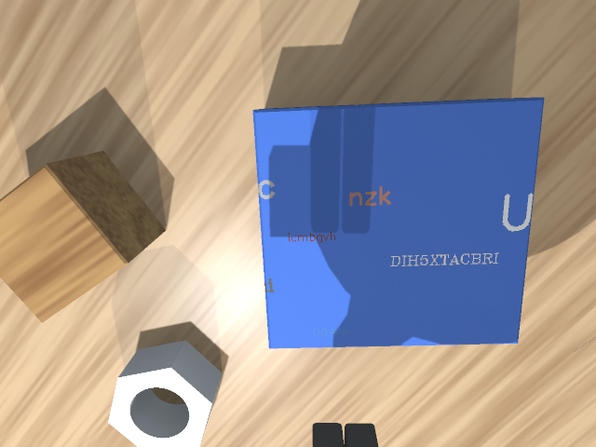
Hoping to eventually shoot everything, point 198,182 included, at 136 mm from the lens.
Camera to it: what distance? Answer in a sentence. It's roughly 167 mm from the lens.
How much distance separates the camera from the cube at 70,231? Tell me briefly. 134 mm.
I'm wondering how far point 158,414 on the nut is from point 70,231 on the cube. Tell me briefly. Straight line: 98 mm.
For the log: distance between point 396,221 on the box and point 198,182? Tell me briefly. 79 mm
